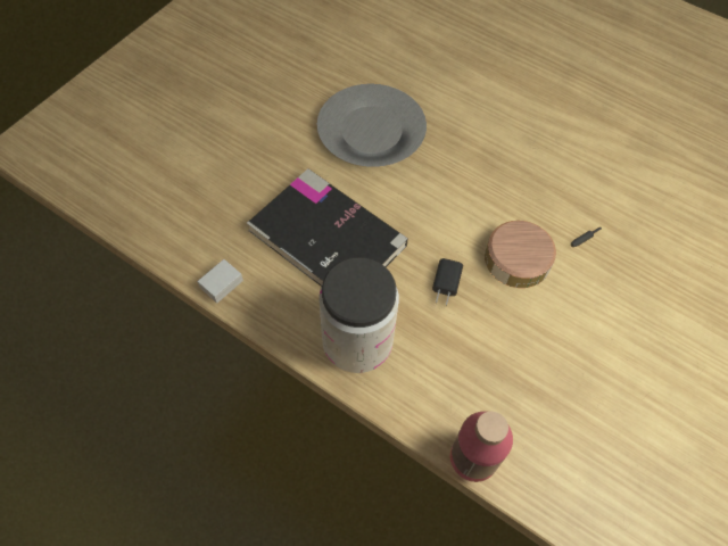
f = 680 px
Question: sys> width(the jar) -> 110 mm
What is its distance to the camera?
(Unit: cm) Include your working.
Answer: True span = 11.0 cm (from the question)
Edge pixels: (320, 315), (396, 315)
Span in the image = 396 − 320 = 76 px
Depth = focal length × true span ÷ span in the image = 680 × 11.0 ÷ 76 = 98.4 cm
